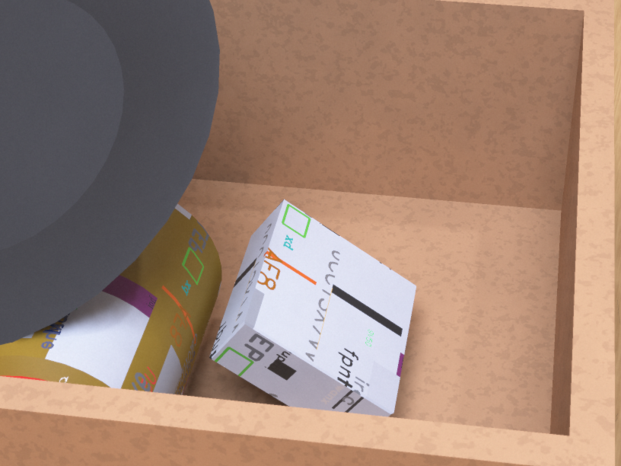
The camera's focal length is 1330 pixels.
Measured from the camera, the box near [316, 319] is 55.4 centimetres away.
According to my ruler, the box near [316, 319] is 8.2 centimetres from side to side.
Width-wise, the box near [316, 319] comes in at 8.2 centimetres.
